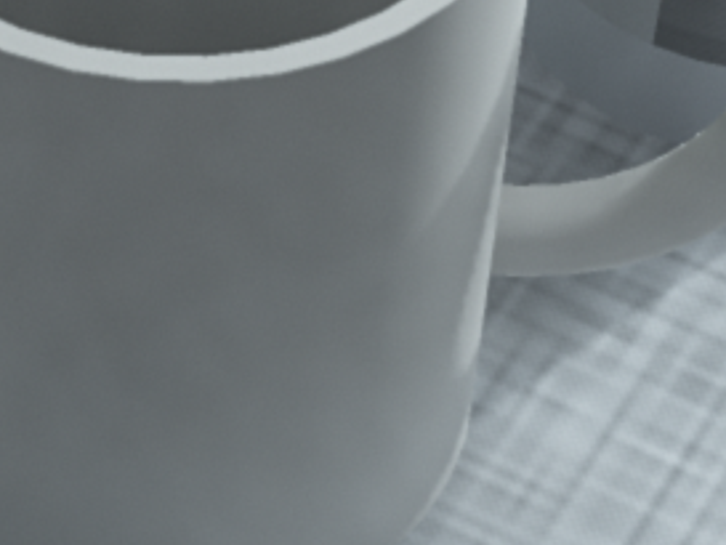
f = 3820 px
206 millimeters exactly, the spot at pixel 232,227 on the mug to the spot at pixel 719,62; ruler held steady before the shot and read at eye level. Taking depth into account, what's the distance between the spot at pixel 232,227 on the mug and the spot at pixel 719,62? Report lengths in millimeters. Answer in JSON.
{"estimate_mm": 206}
